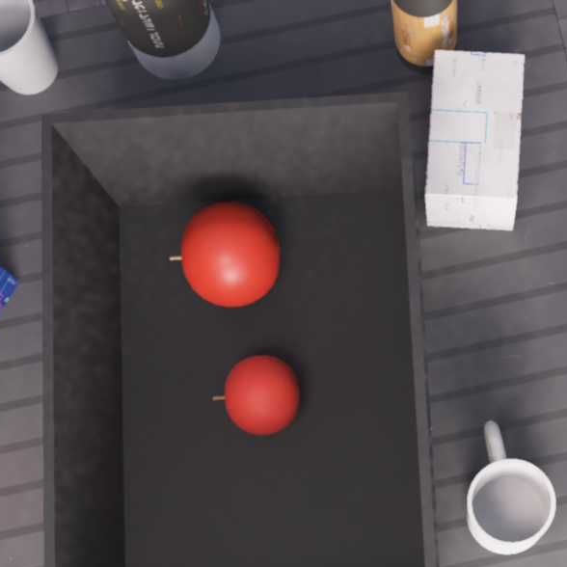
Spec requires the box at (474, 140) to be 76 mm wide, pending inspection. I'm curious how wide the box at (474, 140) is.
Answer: Width-wise, the box at (474, 140) comes in at 71 mm.
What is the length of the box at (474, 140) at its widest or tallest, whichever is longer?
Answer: The span of the box at (474, 140) along its longest direction is 138 mm.
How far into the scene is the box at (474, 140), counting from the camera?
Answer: The range from the camera to the box at (474, 140) is 926 mm.
